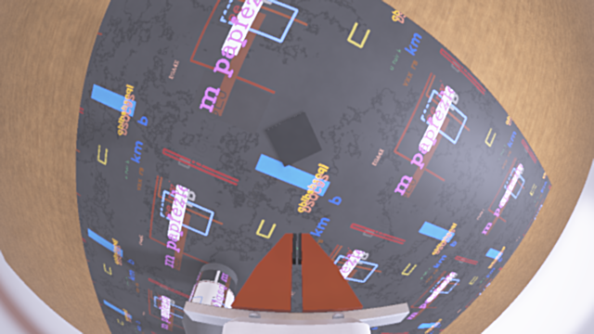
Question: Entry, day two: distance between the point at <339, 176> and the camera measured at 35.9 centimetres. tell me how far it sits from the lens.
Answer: 35.9 centimetres

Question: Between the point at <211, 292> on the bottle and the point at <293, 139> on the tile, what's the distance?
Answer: 30.2 centimetres

